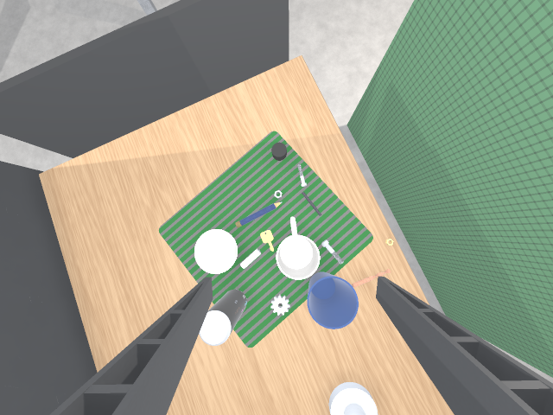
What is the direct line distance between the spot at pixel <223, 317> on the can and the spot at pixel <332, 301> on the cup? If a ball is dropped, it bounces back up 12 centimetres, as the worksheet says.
22 centimetres
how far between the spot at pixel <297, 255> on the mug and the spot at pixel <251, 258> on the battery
10.1 centimetres
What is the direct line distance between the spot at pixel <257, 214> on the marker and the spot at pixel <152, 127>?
34.1 centimetres
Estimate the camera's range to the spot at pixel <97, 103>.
53 centimetres
